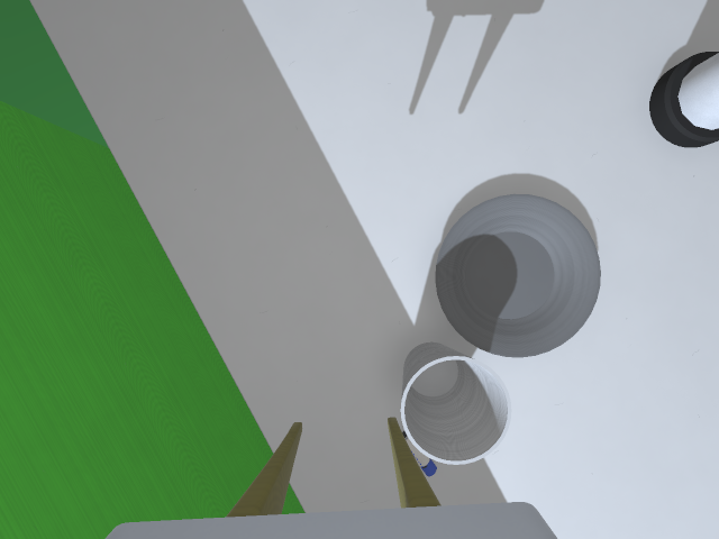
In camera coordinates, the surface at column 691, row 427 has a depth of 344 millimeters.
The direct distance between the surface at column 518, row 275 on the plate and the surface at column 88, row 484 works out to 646 millimeters.
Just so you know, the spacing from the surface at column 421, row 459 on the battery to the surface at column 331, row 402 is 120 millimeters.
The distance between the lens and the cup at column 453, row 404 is 343 millimeters.
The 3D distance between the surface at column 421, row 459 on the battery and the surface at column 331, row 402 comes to 120 millimeters.
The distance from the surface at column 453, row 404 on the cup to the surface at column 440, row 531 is 301 millimeters.
